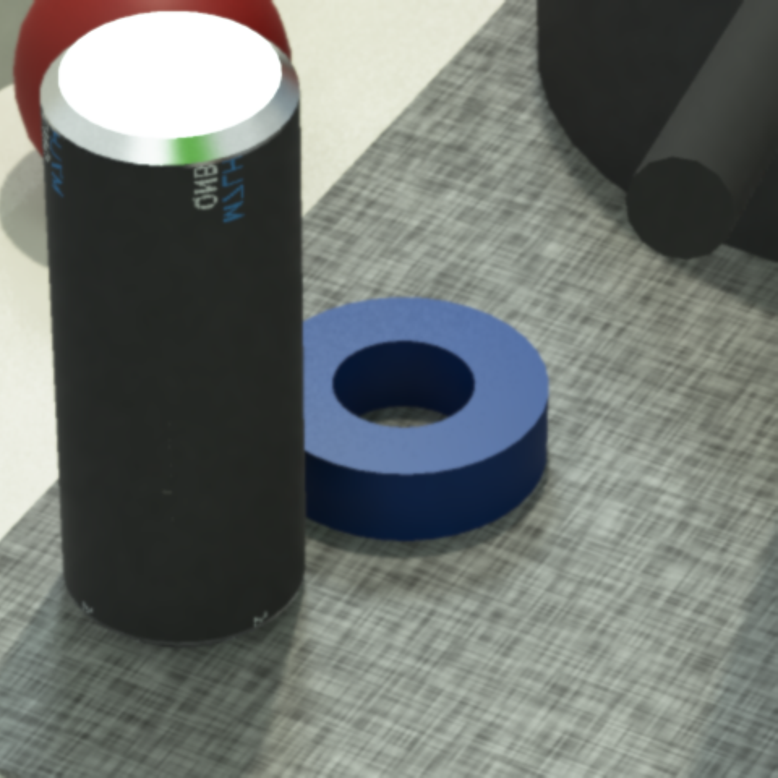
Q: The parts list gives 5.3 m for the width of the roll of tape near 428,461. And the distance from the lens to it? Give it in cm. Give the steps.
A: 5.3 m can't be right, so I'll go by the picture.
Actual size ≈ 5.3 cm
Endpoints: (305, 418), (547, 418)
Size in the image = 547 − 305 = 242 px
Focal length ≈ 5210 px
Distance from the camera = focal length × actual size / size in the image = 5210 × 5.3 / 242 = 114.1 cm
